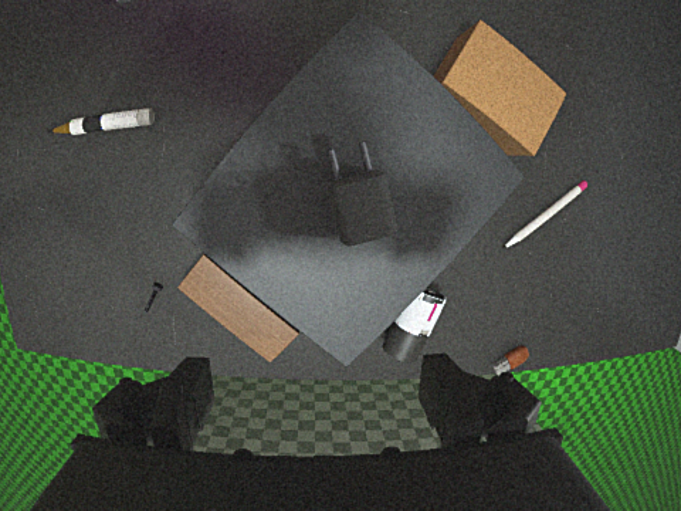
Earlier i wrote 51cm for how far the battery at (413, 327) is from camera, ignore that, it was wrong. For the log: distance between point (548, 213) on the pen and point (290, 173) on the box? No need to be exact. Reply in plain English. approx 24cm
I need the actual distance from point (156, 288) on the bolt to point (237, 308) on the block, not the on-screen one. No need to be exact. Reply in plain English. About 8cm apart.
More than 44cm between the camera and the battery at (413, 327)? Nope
